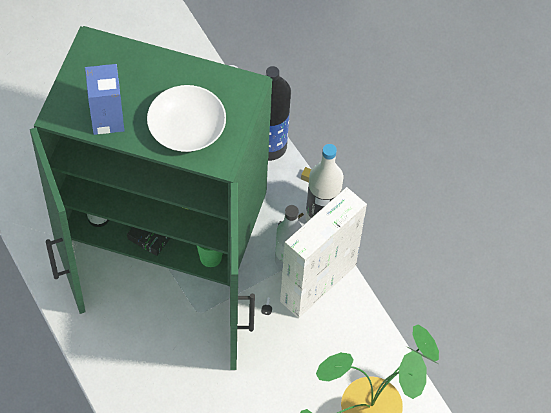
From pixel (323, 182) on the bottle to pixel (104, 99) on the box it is 0.6m.
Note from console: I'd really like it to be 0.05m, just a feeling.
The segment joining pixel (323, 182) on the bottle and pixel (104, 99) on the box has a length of 0.6m.
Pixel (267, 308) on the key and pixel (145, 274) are 0.29m apart.
